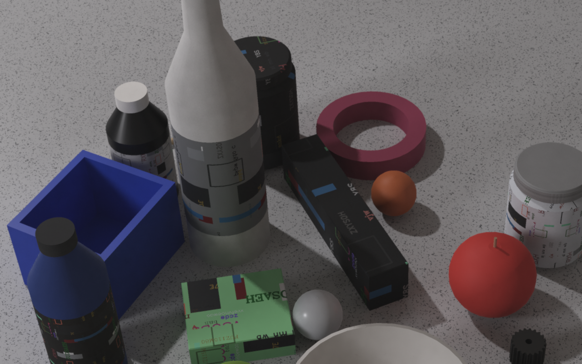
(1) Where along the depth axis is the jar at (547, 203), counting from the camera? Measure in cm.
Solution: roughly 101.4 cm
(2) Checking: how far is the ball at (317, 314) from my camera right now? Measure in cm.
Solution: roughly 99.2 cm
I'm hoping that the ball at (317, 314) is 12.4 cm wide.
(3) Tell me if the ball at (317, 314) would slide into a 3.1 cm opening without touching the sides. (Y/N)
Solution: N
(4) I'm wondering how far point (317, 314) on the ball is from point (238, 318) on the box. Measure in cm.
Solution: roughly 6.8 cm
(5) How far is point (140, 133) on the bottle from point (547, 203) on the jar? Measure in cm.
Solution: roughly 36.8 cm
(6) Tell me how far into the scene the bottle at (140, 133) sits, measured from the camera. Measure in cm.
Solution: roughly 108.7 cm
